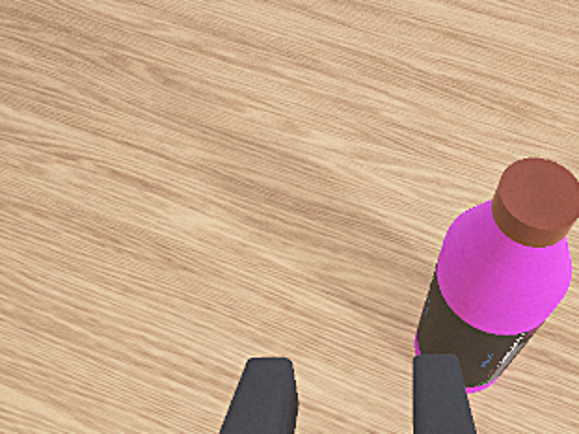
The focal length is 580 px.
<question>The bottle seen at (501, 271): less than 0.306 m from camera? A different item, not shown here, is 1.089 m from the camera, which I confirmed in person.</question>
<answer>yes</answer>
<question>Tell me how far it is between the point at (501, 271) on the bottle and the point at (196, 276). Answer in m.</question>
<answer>Just about 0.213 m.</answer>
